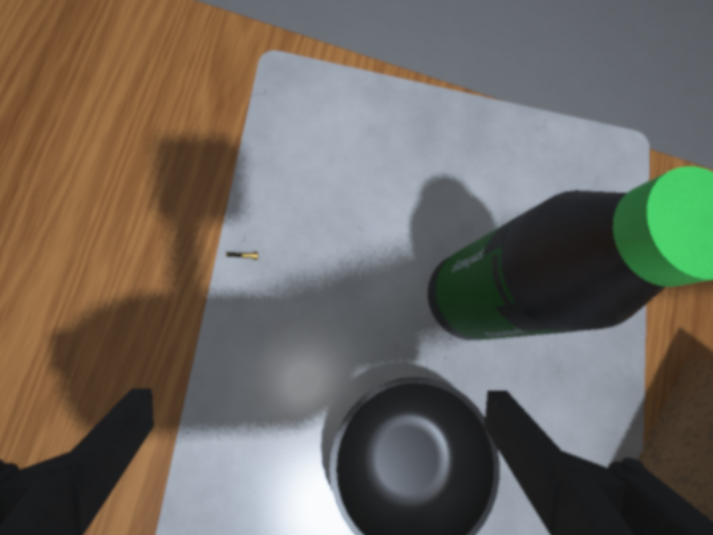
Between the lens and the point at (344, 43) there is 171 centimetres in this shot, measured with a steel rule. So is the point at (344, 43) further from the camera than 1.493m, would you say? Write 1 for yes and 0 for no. 1
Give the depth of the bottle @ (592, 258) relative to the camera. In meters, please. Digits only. 0.192
